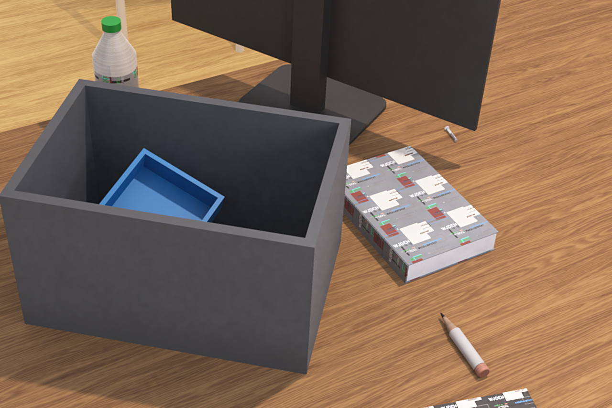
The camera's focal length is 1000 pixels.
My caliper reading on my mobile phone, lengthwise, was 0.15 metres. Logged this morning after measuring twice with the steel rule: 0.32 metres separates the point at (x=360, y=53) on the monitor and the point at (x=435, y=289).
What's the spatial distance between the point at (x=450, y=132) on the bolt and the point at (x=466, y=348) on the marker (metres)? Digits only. 0.37
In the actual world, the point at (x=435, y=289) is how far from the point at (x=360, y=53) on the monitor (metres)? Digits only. 0.32
